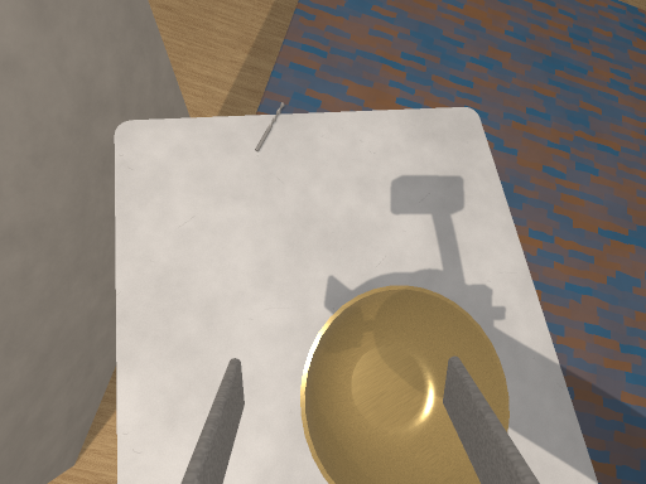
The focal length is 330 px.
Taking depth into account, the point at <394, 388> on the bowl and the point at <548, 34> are 460 millimetres apart.
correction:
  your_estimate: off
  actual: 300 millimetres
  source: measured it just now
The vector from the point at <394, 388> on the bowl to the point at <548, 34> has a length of 300 millimetres.
